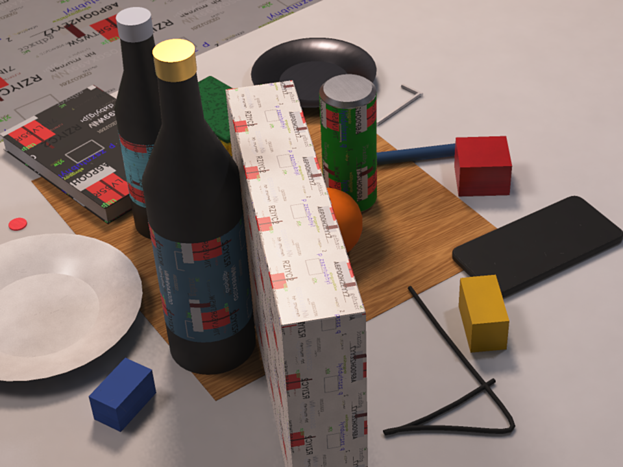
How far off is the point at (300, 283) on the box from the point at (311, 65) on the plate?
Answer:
61.7cm.
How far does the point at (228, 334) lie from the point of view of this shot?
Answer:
100.8cm.
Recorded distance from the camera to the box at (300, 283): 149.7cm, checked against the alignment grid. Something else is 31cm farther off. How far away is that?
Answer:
180.7cm.
